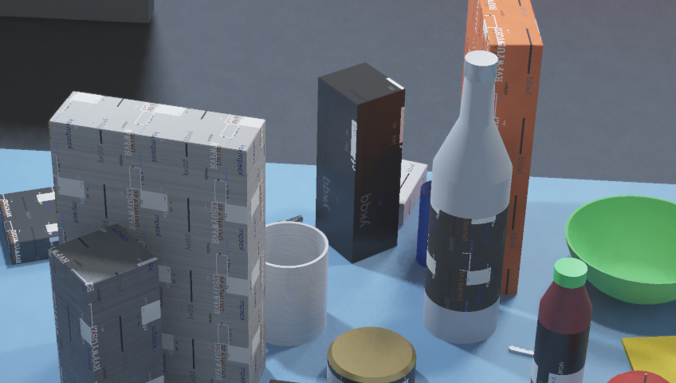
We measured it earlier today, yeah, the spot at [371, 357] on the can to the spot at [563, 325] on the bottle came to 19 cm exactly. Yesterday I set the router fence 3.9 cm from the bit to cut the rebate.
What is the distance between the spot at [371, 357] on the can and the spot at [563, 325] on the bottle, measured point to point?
19 cm

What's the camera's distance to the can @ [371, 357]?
152 cm

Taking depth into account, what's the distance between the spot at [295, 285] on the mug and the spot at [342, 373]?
10 cm

